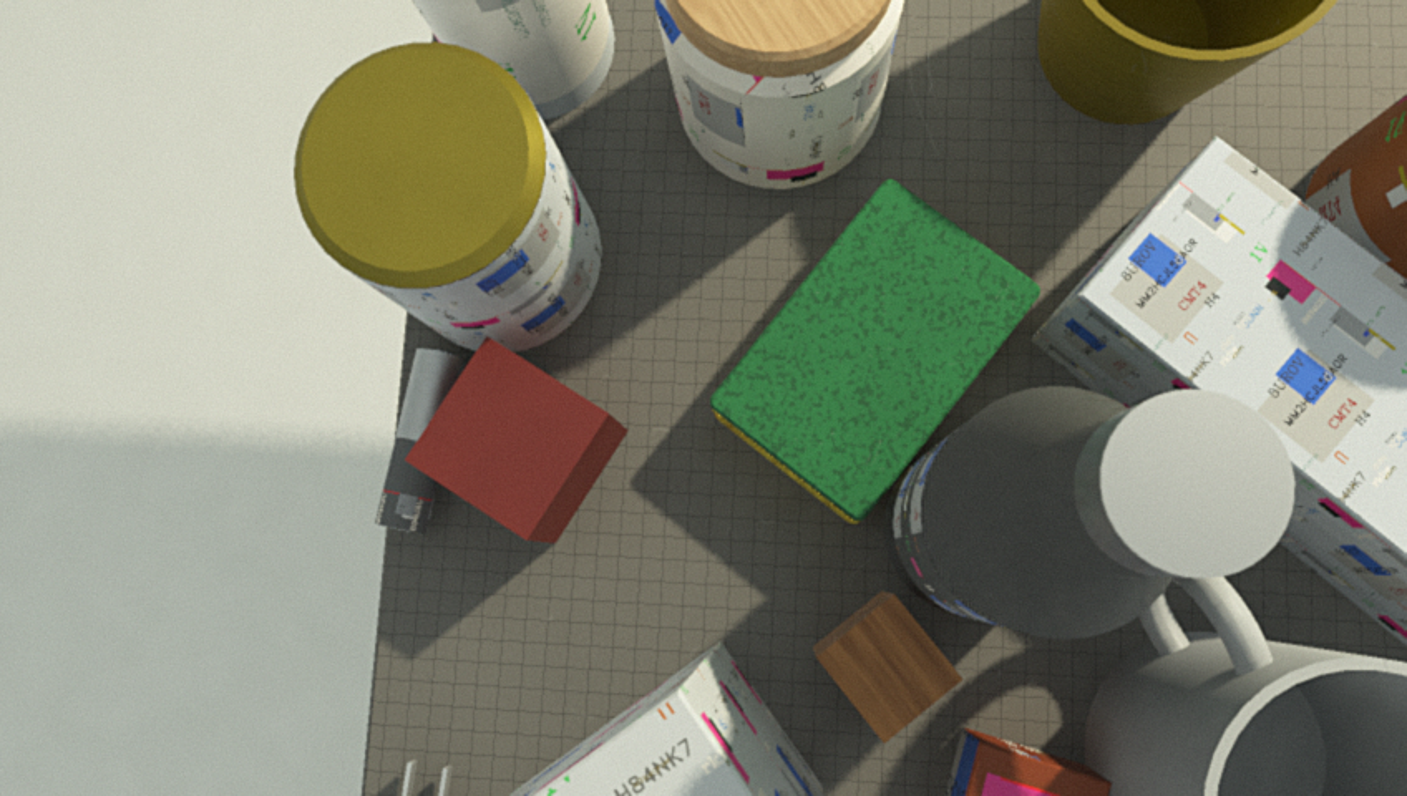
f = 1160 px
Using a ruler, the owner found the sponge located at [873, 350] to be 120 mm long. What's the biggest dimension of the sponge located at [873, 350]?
120 mm

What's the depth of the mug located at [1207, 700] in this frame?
about 366 mm

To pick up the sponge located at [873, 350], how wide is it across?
about 77 mm

